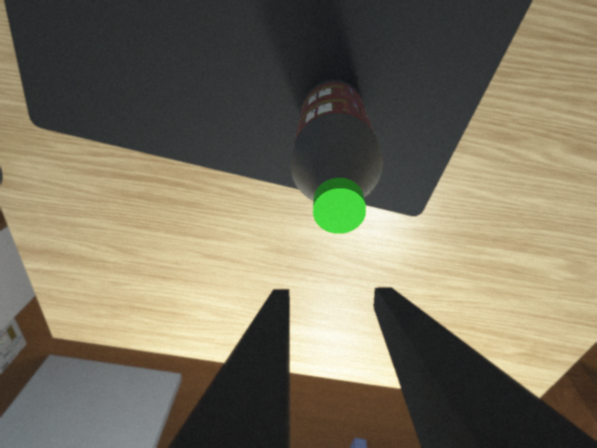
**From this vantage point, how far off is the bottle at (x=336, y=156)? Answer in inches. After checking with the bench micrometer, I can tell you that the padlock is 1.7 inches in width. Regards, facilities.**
8.2 inches.

